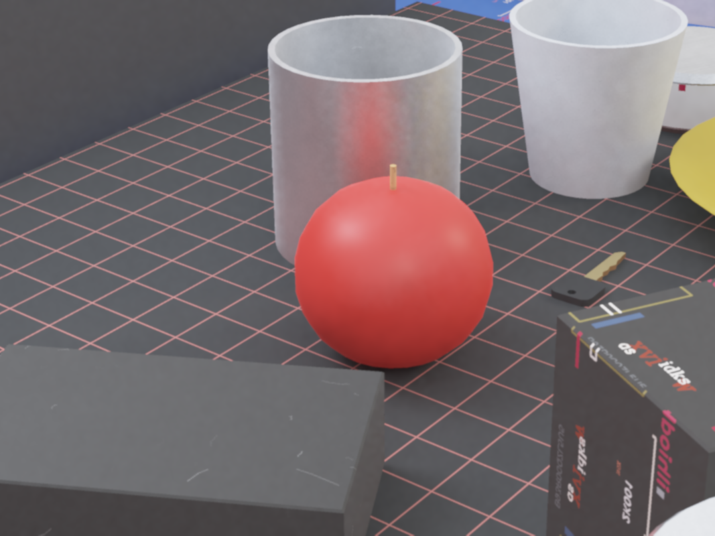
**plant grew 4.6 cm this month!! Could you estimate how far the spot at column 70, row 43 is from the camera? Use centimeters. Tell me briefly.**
The depth is 89.3 centimetres.

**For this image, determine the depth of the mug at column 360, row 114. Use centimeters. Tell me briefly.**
Depth: 70.7 centimetres.

